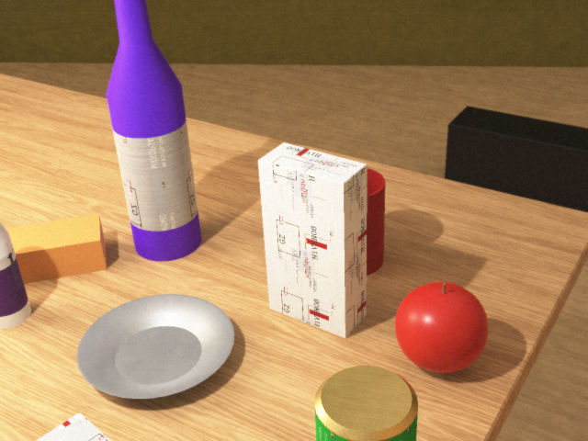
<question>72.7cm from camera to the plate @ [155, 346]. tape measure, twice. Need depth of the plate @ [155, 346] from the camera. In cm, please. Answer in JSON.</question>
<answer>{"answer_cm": 72.7}</answer>
